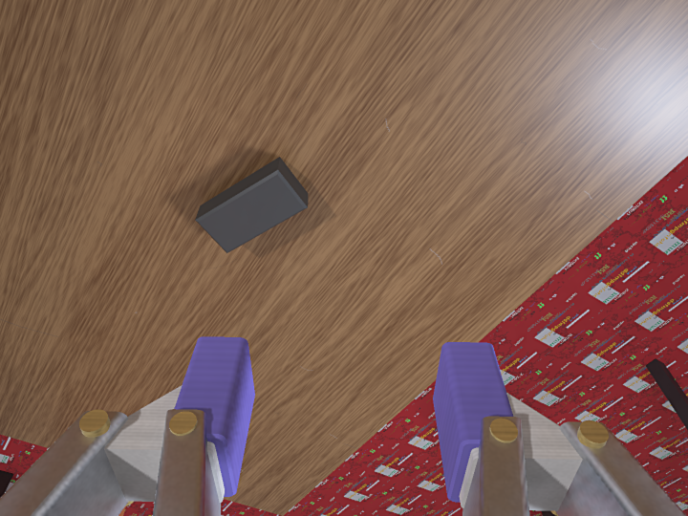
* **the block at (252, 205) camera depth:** 27.8 cm
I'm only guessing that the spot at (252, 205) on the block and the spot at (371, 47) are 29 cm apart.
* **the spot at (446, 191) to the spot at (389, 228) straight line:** 4 cm
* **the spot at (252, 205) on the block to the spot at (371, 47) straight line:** 9.9 cm
